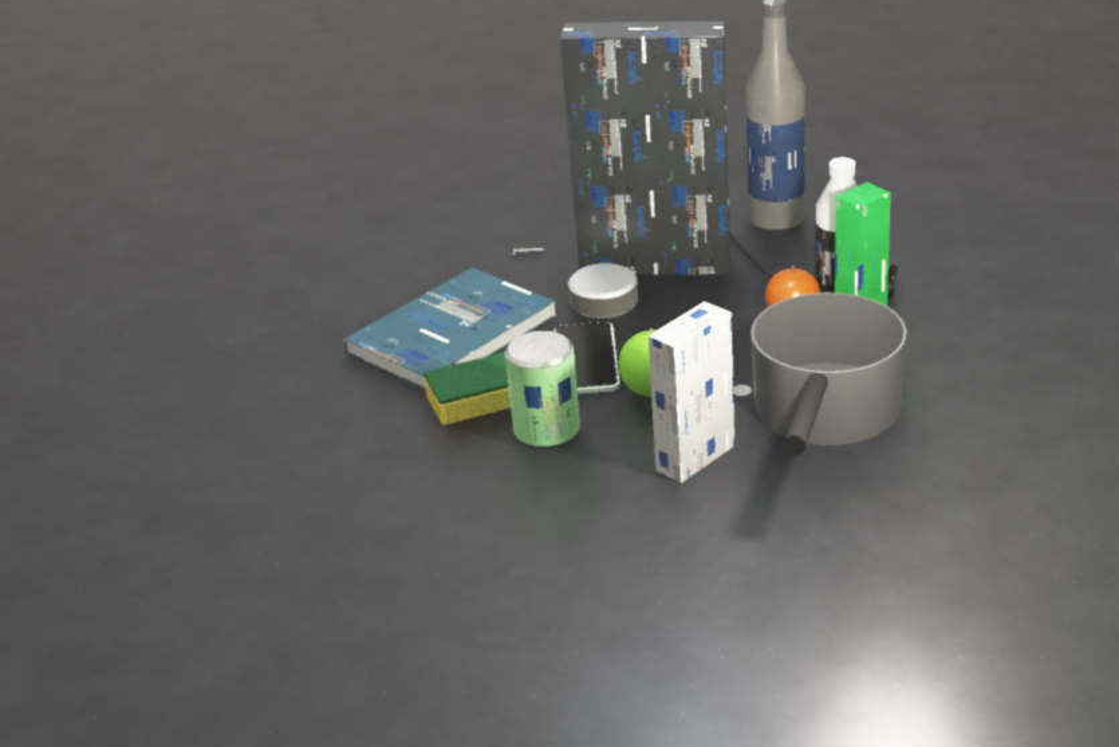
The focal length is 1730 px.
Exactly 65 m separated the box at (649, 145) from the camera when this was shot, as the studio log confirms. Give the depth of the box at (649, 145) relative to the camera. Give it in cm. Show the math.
65 m can't be right, so I'll go by the picture.
Physical span ≈ 32.5 cm
Edges: (642, 22), (649, 274)
Apparent span = √((649 − 642)² + (274 − 22)²) = 252 px
Depth = focal length × physical span ÷ apparent span = 1730 × 32.5 ÷ 252 = 223.1 cm
